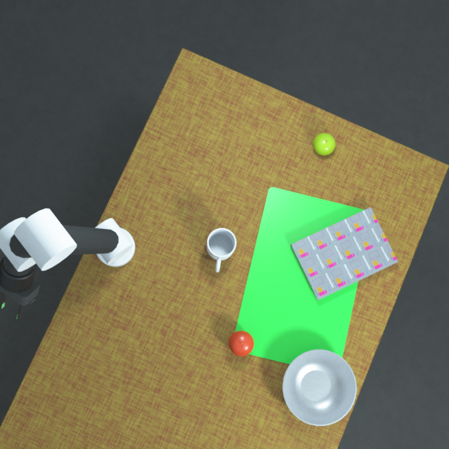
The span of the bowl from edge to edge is 0.19 metres.
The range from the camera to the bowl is 1.79 metres.
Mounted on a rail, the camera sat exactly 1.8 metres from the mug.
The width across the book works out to 0.16 metres.
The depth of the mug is 1.8 metres.
